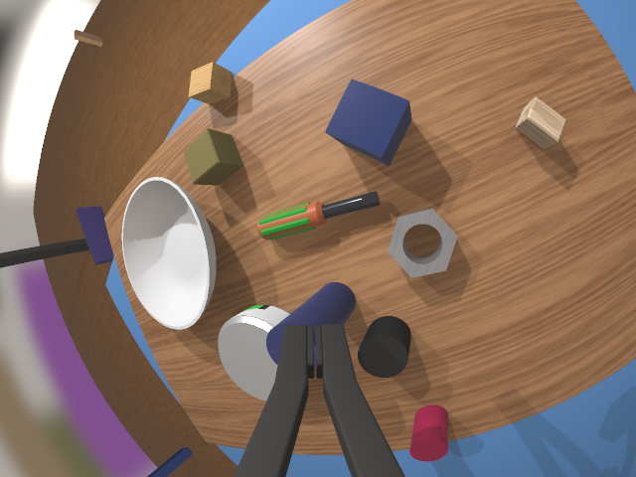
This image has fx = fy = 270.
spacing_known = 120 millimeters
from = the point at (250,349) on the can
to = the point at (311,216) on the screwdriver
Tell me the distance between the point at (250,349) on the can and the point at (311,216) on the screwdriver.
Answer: The answer is 120 millimeters.
